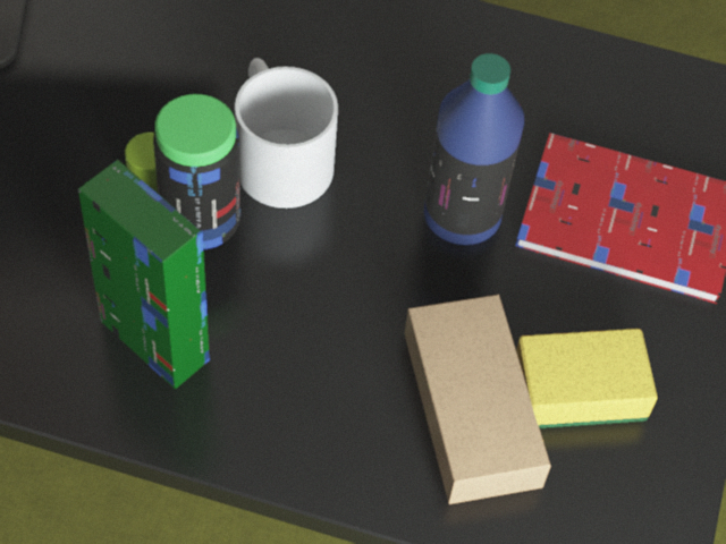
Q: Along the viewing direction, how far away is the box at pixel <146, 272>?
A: 1.13 m
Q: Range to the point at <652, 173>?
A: 1.384 m
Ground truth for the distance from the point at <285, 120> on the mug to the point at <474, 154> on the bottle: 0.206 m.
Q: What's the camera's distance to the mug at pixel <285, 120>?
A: 1.286 m
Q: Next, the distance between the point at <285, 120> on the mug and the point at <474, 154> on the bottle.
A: 0.206 m
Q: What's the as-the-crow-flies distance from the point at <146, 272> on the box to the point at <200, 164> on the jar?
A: 0.12 m
